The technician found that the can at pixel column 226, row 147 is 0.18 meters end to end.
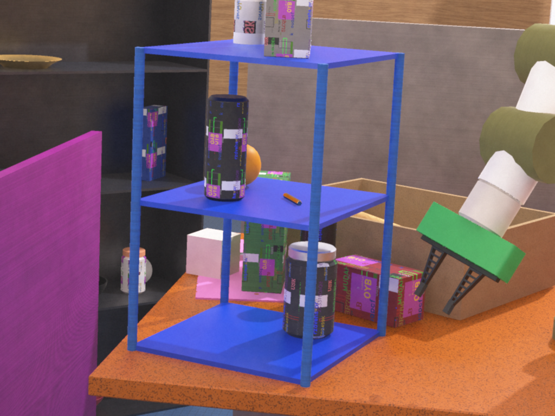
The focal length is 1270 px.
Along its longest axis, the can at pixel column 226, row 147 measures 0.18 meters.
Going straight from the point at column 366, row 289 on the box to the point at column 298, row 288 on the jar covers 0.21 meters.
